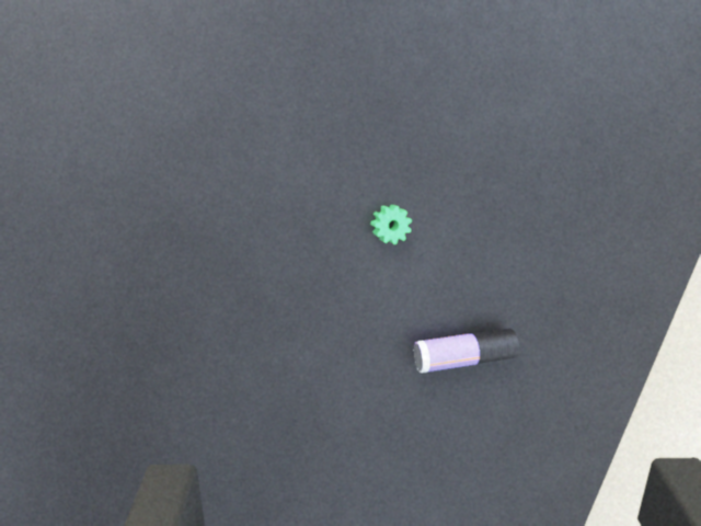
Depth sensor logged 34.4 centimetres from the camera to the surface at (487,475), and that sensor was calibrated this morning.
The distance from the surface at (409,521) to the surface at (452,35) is 25.4 centimetres.
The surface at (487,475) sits 34.4 centimetres from the camera.
